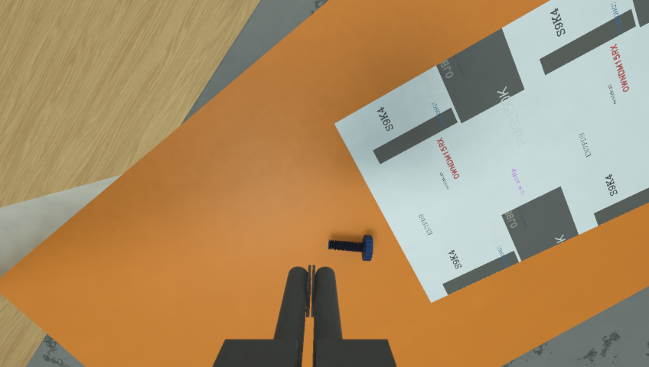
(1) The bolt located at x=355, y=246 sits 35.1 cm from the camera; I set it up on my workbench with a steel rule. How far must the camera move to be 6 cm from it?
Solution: 29.1 cm
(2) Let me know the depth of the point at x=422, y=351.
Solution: approximately 41.3 cm
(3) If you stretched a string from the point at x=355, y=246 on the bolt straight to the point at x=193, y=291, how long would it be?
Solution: approximately 24.5 cm
